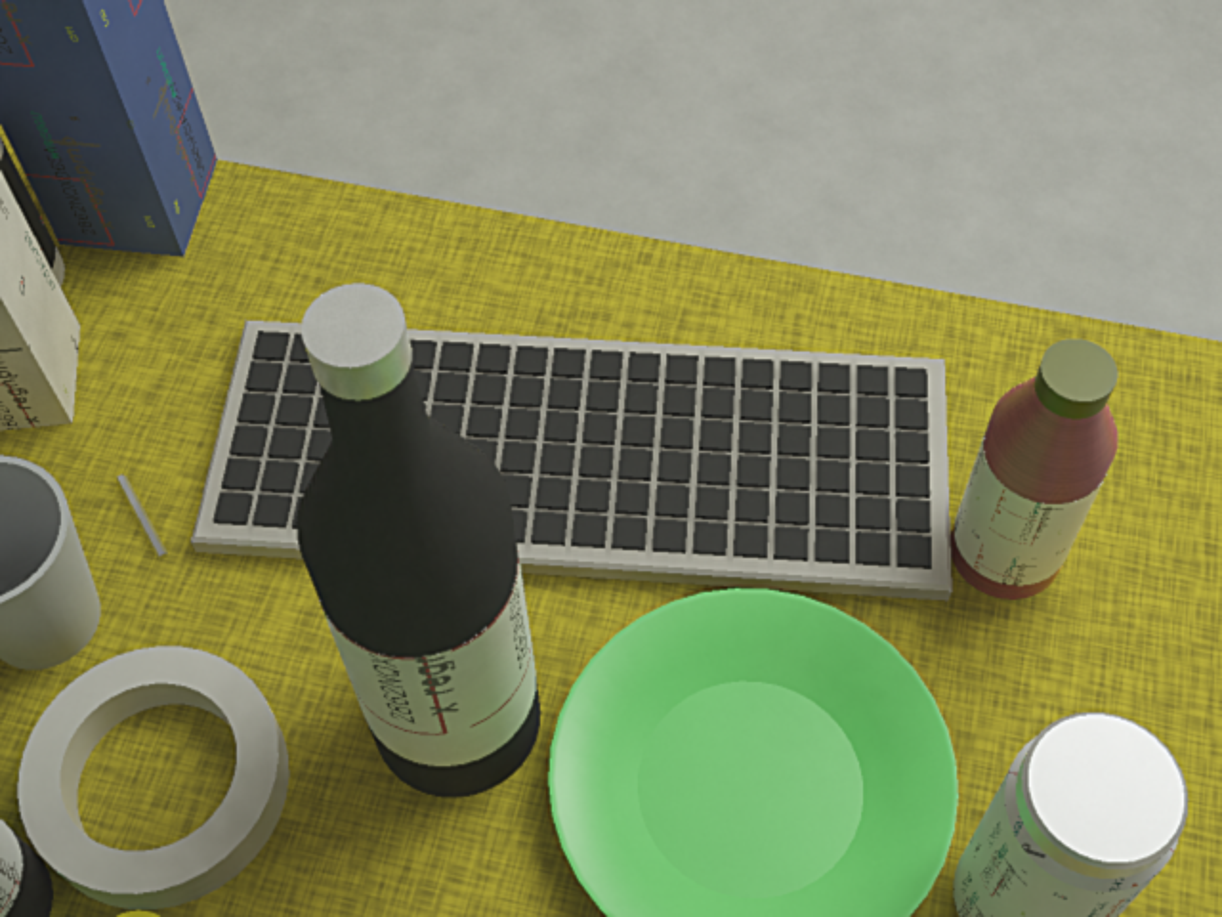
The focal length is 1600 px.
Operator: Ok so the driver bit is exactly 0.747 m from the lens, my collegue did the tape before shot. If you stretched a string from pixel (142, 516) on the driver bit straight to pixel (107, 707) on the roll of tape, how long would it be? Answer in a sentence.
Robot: I get 0.101 m.
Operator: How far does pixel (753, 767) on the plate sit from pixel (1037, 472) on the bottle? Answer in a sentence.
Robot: I get 0.172 m.
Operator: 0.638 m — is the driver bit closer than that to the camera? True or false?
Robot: false
